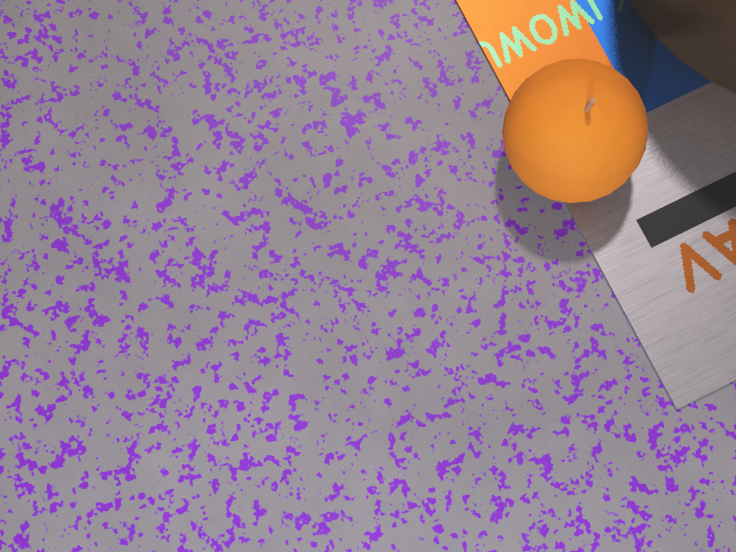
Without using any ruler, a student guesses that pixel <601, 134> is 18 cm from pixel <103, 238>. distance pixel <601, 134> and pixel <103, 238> ~22.7 cm
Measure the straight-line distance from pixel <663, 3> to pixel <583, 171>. ~9.7 cm
